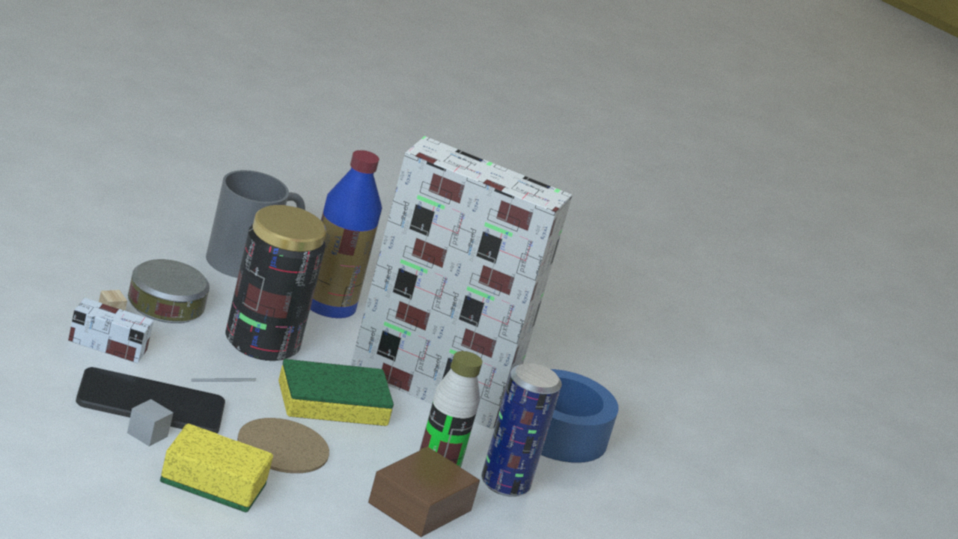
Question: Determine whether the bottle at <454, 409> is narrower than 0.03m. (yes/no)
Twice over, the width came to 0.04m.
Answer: No.

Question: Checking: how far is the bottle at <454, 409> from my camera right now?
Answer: ~2.46m.

